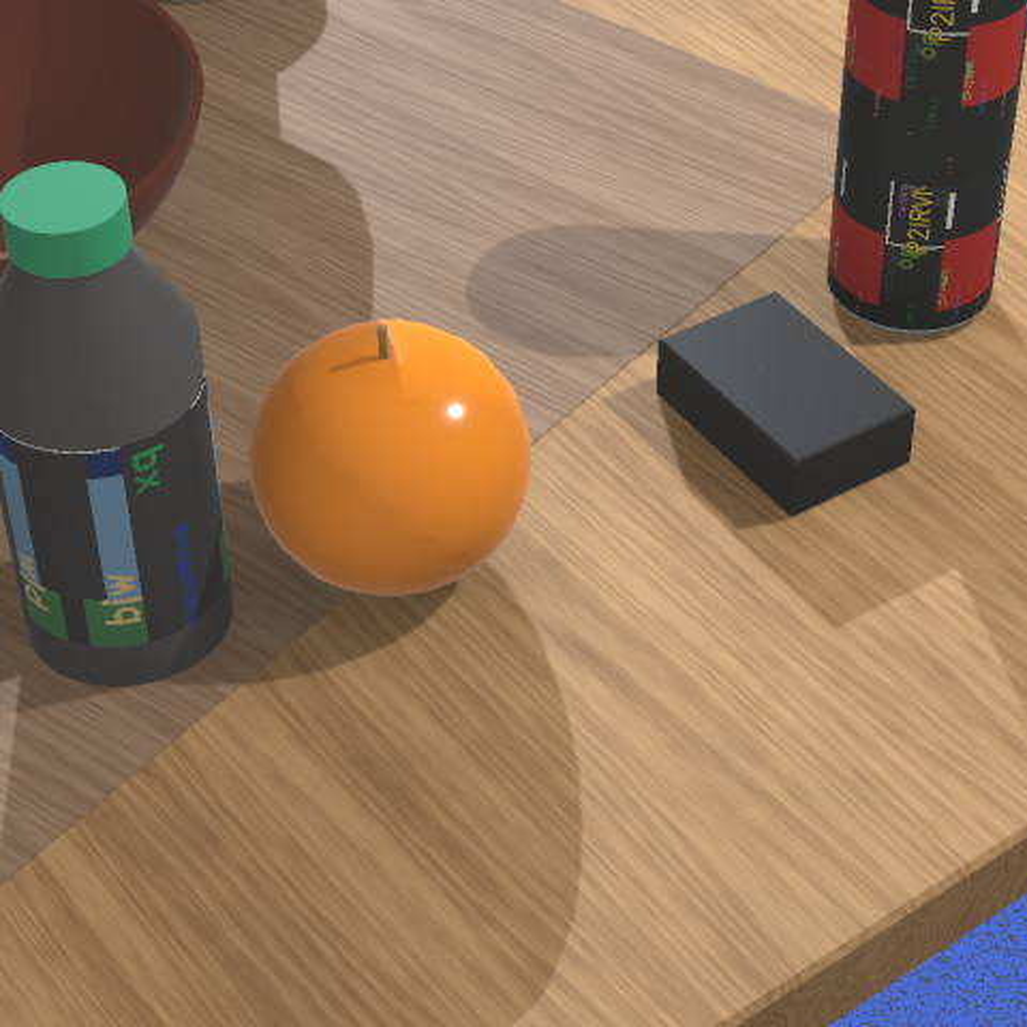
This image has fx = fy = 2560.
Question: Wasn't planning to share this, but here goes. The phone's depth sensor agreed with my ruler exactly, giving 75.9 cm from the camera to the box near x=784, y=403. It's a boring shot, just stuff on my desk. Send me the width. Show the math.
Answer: Depth = 75.9 cm (given)
Edge pixels: (730, 458), (836, 343)
Size in pixels = √((836 - 730)² + (458 - 343)²) = 156 px
Physical size = depth × size in pixels / focal length = 75.9 × 156 / 2560 = 4.6 cm
